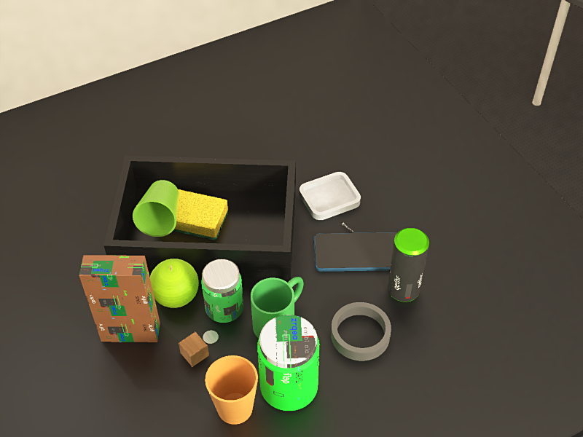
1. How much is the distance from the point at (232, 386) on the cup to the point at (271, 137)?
0.54 metres
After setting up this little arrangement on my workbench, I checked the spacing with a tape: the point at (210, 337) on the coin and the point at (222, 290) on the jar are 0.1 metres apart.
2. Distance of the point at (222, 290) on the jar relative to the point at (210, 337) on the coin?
0.1 metres
